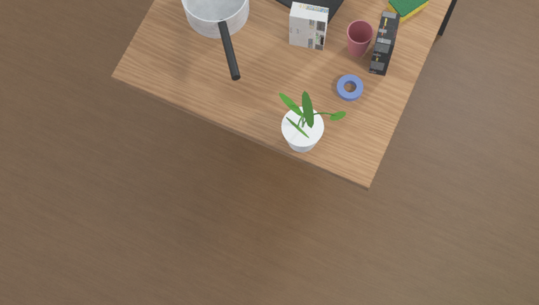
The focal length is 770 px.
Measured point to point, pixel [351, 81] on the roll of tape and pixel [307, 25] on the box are 0.2m apart.
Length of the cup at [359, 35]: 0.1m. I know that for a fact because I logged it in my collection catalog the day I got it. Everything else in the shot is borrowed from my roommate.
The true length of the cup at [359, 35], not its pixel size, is 0.1m.
